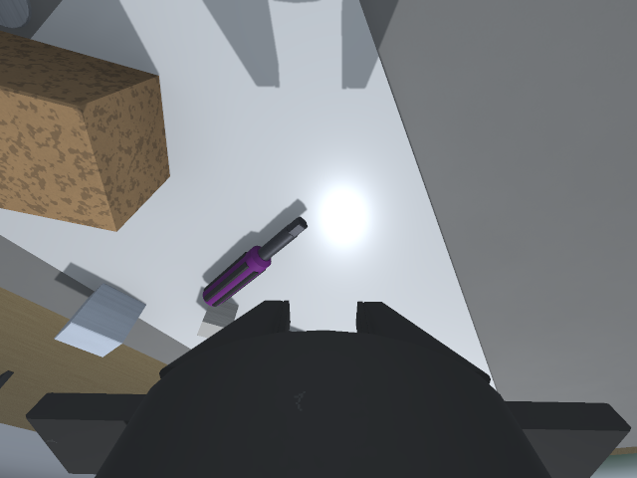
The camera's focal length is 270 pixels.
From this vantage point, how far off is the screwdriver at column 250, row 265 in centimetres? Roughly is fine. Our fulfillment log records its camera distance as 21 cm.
21 cm

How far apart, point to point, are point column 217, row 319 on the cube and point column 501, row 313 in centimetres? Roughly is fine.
About 28 cm

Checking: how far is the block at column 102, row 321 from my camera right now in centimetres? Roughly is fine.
About 25 cm

